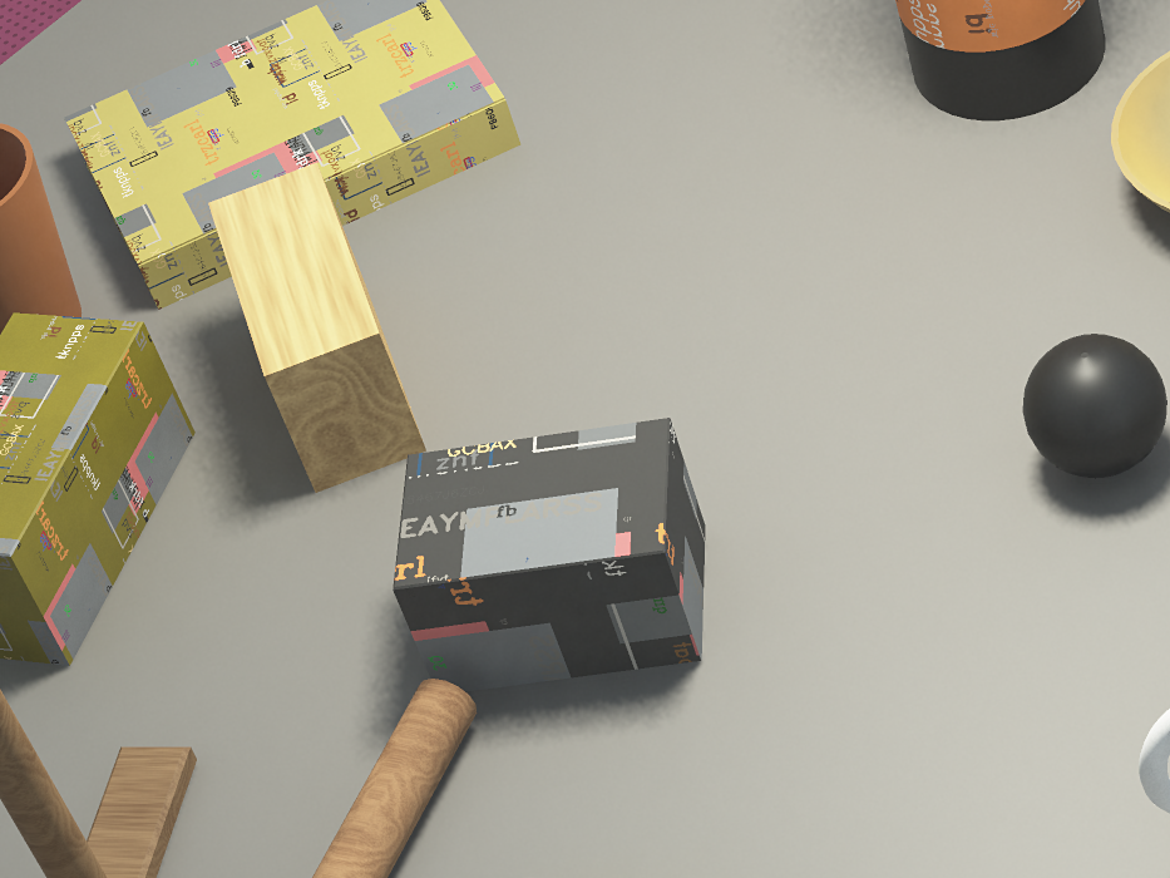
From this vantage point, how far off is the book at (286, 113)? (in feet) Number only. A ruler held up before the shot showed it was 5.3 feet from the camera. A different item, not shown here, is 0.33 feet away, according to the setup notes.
5.3
